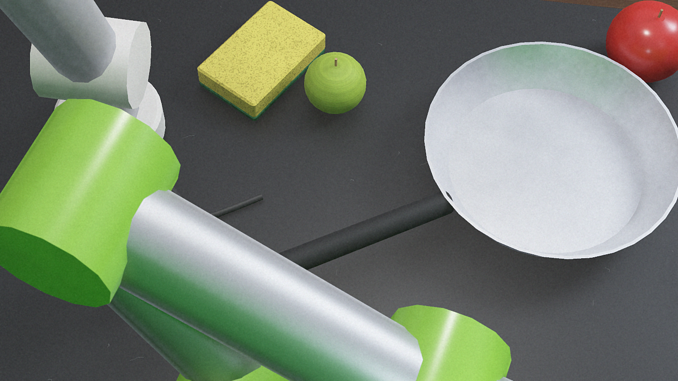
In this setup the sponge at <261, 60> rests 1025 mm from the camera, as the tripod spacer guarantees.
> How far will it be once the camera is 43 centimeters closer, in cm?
59.5 centimeters
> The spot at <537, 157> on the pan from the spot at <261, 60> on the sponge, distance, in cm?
28.4 centimeters
